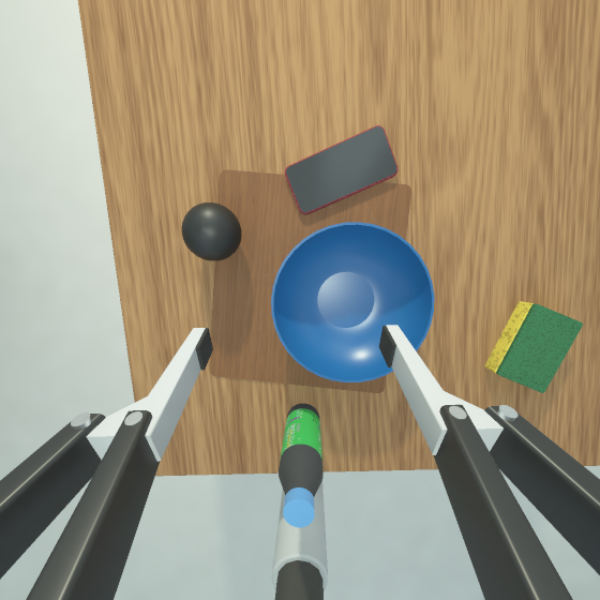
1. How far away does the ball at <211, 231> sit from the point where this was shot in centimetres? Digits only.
29.9
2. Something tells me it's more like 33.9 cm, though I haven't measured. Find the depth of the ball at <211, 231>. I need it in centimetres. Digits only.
29.9
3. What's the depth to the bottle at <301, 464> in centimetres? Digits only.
27.8
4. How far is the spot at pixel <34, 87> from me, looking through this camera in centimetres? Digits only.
102.3
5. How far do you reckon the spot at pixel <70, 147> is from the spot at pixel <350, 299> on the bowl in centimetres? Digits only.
135.8
